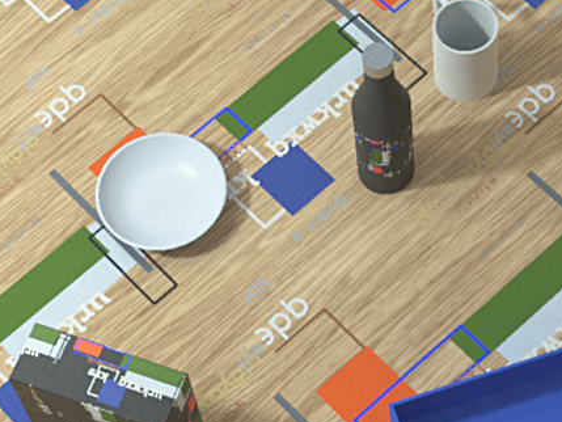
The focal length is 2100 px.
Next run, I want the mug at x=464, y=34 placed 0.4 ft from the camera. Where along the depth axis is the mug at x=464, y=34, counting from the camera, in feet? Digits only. 7.4
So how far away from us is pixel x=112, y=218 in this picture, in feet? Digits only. 7.2
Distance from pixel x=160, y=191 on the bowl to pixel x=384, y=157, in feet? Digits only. 0.8
